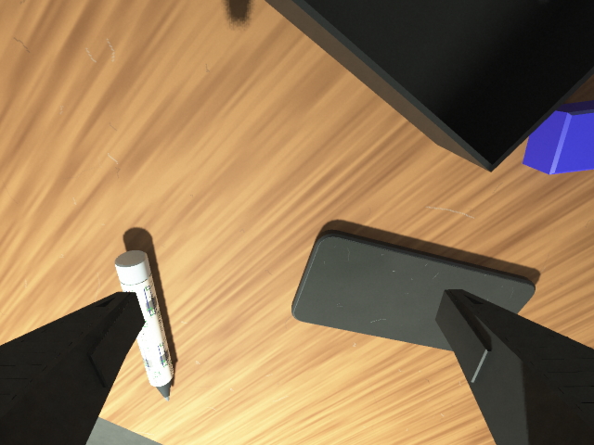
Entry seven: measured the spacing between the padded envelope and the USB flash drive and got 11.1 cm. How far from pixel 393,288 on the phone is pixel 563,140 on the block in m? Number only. 0.12
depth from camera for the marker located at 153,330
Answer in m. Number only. 0.201
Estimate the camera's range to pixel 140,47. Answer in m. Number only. 0.136
